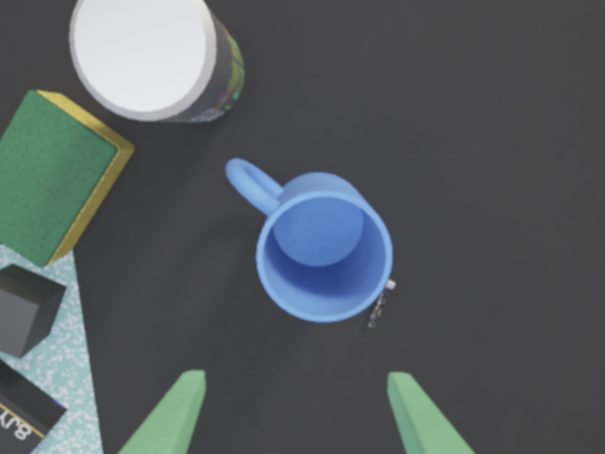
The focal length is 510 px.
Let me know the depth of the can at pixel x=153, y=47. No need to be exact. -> roughly 9 in
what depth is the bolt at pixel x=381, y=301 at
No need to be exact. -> roughly 15 in
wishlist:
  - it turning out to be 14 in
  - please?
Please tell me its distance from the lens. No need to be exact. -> roughly 15 in
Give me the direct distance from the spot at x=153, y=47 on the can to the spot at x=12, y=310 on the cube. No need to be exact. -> roughly 8 in
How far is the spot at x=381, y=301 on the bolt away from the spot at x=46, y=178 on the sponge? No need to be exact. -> roughly 10 in
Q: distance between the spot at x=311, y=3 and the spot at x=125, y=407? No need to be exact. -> roughly 13 in
